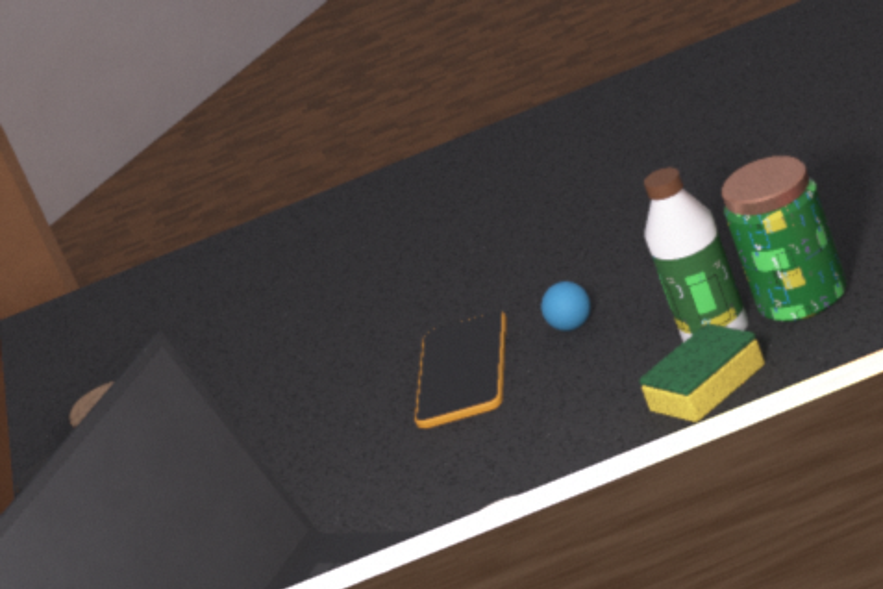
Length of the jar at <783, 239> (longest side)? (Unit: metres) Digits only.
0.14
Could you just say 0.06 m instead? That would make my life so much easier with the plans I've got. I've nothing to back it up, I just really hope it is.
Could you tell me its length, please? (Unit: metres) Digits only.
0.14
